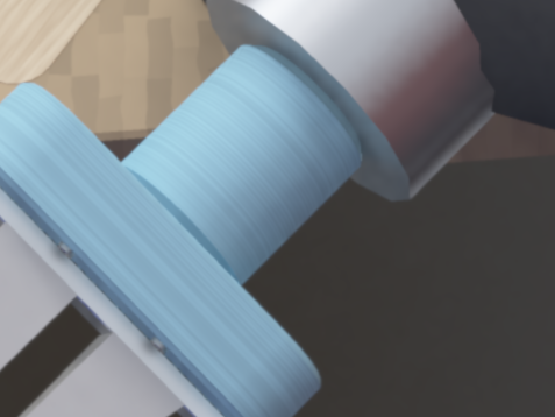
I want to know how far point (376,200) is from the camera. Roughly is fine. 65 in
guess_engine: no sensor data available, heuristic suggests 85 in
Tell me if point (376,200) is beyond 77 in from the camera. No
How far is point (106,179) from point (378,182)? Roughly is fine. 3 in
